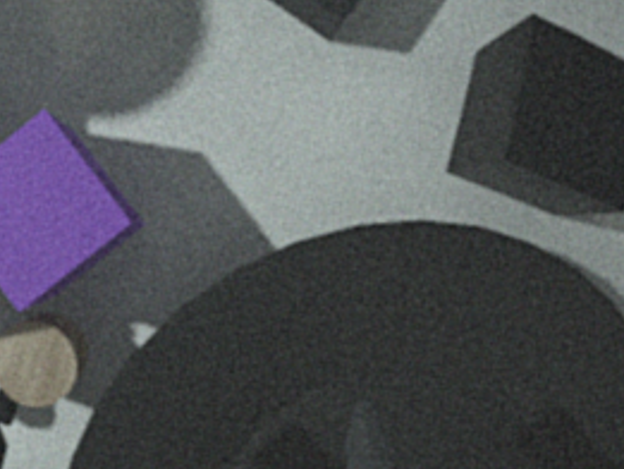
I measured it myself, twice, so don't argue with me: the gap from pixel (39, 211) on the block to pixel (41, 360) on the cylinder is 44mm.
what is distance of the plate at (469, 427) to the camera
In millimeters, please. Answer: 195mm.
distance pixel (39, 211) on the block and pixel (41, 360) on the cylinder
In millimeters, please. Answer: 44mm.
